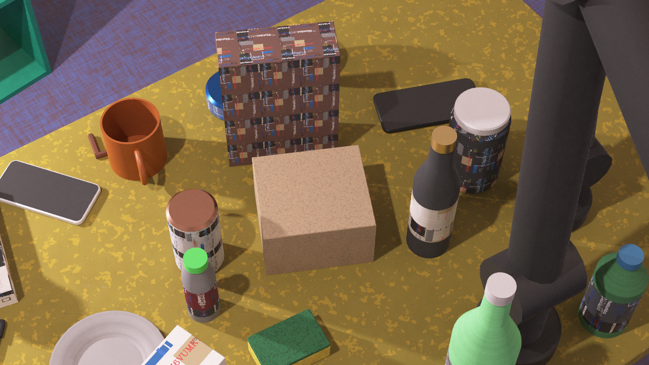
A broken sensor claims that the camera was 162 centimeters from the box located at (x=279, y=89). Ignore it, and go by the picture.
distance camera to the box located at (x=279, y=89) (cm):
141
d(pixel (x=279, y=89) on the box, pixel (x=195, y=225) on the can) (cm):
22
